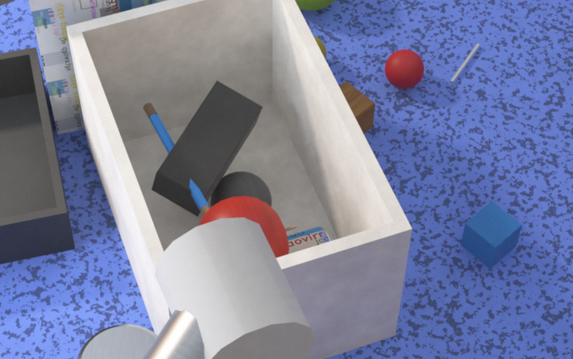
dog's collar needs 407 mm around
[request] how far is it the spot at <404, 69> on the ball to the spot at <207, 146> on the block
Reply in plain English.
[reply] roughly 244 mm
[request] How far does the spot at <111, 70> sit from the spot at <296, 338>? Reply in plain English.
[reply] approx 536 mm
